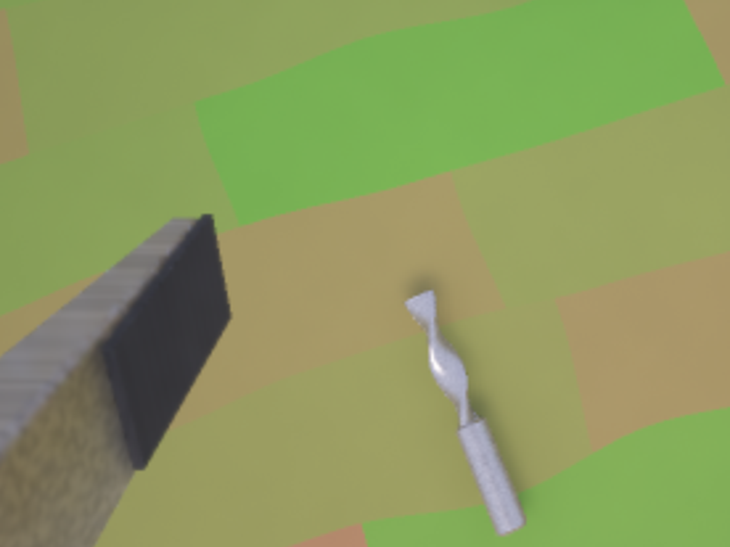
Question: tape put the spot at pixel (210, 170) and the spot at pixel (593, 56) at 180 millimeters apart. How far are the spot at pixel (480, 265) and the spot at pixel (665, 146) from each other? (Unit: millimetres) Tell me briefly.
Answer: 98 millimeters

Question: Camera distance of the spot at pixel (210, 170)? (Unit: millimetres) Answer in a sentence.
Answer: The camera is 429 millimeters from the spot at pixel (210, 170).

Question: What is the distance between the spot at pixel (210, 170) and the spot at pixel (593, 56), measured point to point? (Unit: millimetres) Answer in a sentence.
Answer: The stated value is 180 millimeters.

